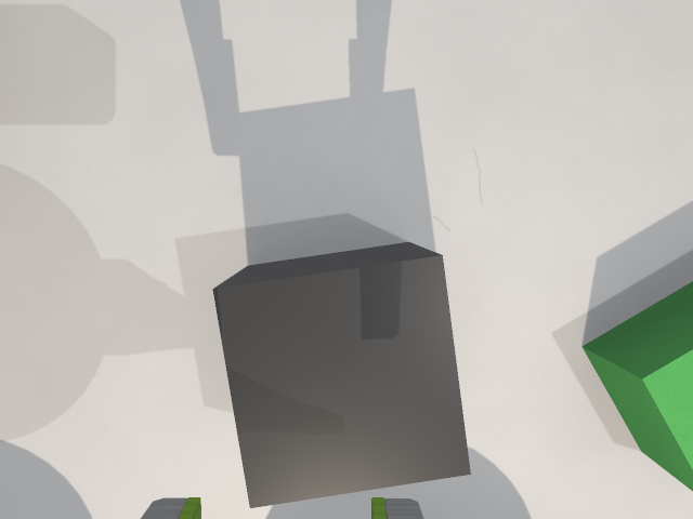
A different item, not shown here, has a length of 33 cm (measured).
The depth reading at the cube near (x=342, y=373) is 13 cm.
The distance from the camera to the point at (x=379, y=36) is 18 cm.
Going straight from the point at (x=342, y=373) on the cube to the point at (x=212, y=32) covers 12 cm.
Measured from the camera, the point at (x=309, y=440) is 13 cm away.
